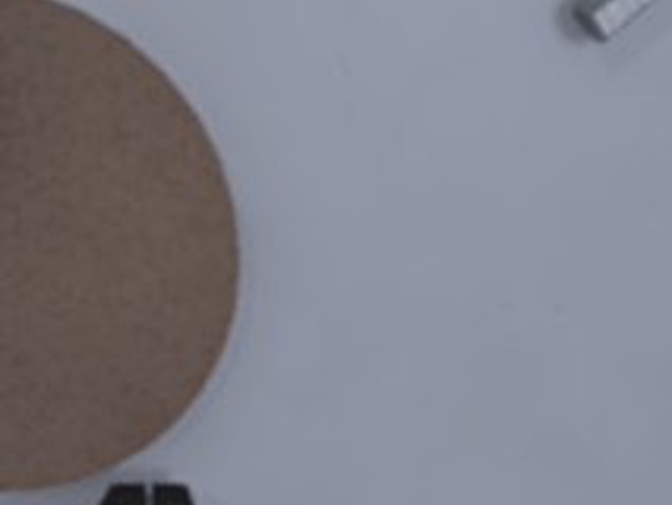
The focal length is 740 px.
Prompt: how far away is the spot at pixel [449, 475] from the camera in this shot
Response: 0.158 metres

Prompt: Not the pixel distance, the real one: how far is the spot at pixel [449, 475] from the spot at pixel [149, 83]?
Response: 0.104 metres

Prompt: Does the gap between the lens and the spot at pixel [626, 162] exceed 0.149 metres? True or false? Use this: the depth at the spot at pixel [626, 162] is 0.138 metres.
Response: False

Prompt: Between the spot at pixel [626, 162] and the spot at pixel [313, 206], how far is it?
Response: 0.063 metres

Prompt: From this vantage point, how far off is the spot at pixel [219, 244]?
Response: 0.125 metres

